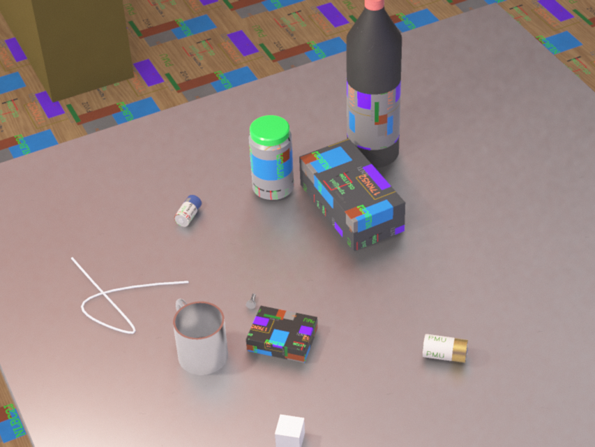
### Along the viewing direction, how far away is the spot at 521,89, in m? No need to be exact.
2.3 meters.

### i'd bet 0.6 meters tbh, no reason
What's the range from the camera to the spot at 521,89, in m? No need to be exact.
2.3 meters.

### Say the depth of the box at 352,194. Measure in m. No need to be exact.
2 meters.

